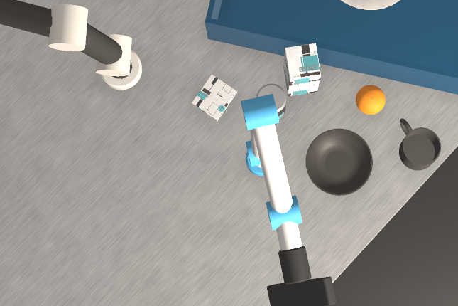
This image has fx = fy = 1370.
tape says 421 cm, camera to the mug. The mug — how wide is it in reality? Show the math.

Distance ≈ 421.0 cm (given)
Endpoints: (400, 144), (440, 145)
Size in pixels = √((440 - 400)² + (145 - 144)²) = 40 px
Physical size = distance · size in pixels / focal length = 421.0 · 40 / 1370 = 12.3 cm
